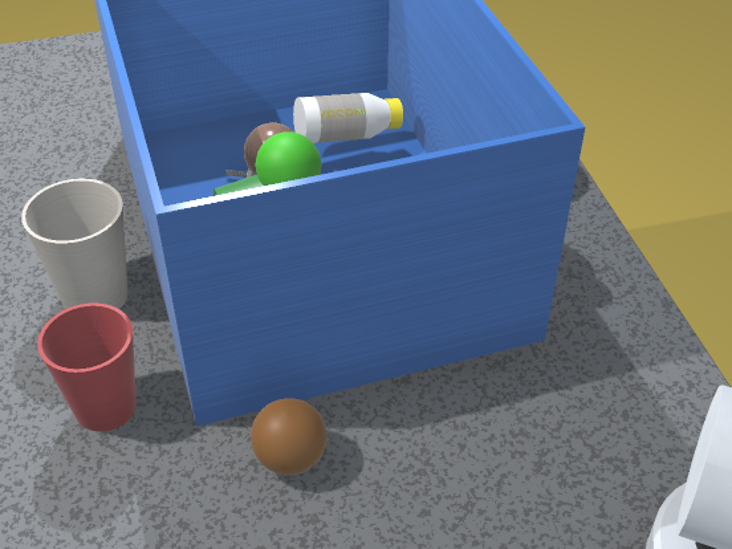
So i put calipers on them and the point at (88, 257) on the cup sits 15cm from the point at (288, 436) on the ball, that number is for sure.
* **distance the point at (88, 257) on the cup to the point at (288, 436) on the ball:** 15cm
